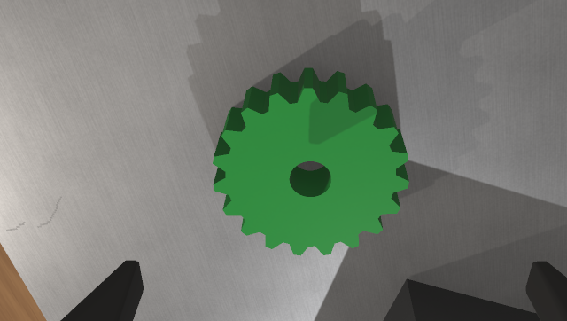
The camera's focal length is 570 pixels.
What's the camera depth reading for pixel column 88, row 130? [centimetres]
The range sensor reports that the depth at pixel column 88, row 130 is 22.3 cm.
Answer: The depth is 22.3 cm.
